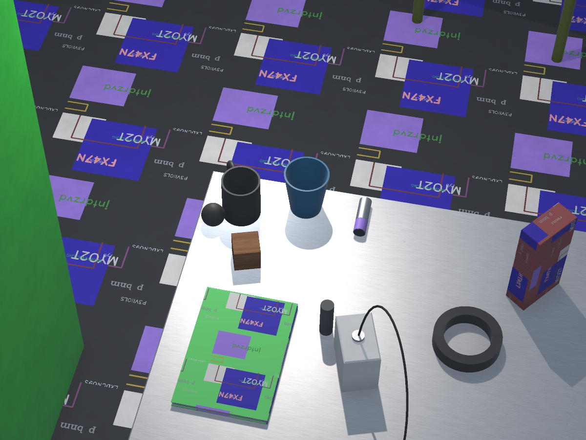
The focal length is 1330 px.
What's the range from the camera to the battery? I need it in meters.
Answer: 2.23 m
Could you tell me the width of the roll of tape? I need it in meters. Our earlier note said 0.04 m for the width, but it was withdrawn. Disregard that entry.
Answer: 0.11 m
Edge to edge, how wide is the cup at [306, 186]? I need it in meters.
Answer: 0.07 m
